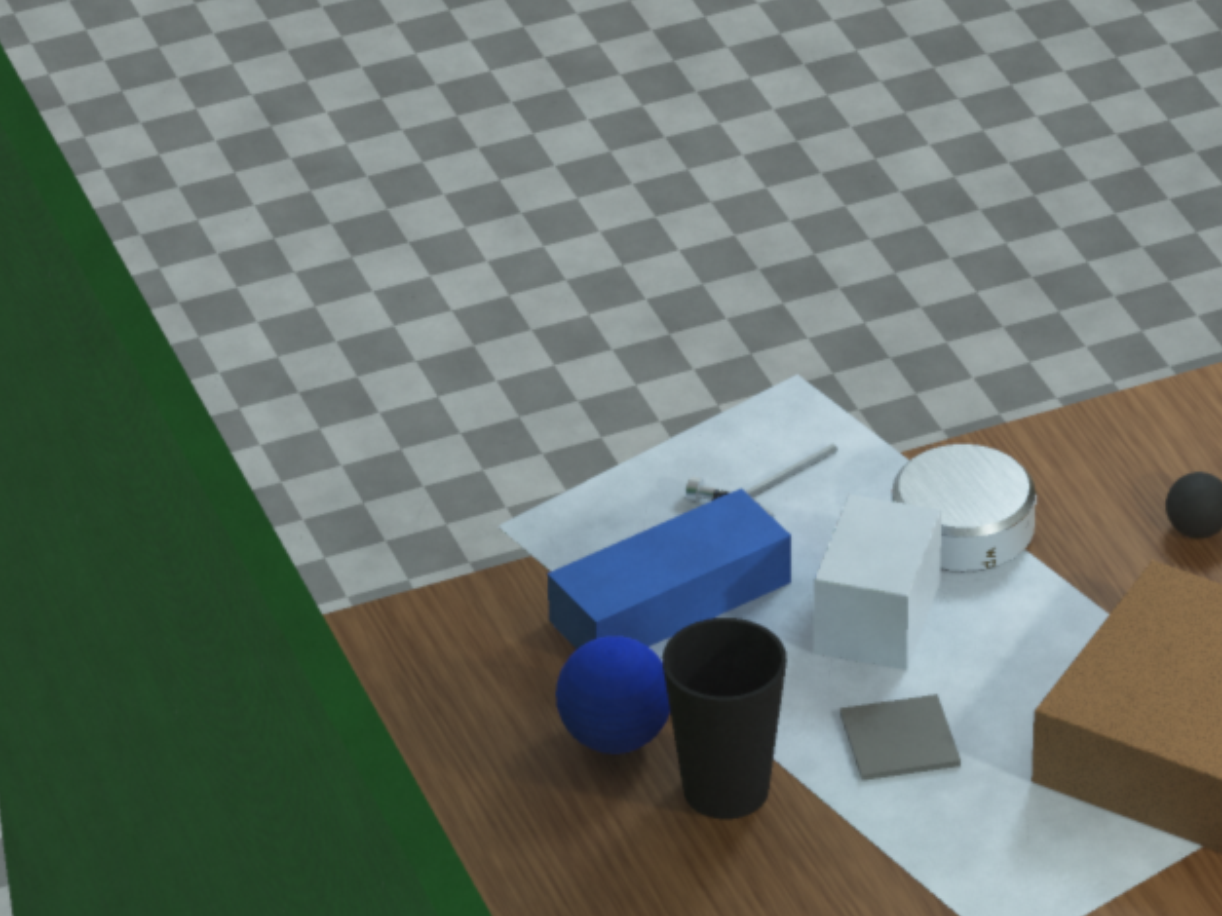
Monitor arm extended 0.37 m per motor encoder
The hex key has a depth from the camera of 3.3 m.
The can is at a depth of 3.22 m.
